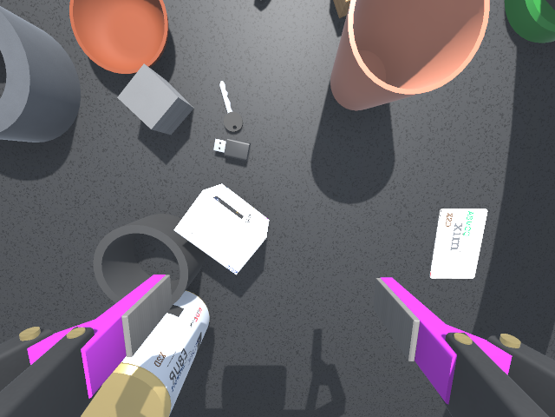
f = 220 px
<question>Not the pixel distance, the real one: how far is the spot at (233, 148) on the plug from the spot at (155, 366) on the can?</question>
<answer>Roughly 20.1 cm</answer>
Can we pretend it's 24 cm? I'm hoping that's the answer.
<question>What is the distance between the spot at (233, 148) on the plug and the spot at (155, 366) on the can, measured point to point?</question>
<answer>Roughly 20.1 cm</answer>
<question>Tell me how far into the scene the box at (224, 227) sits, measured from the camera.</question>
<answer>Roughly 18.8 cm</answer>
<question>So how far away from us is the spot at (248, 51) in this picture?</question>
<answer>Roughly 22.2 cm</answer>
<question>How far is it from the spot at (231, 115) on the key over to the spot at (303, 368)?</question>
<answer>Roughly 32.7 cm</answer>
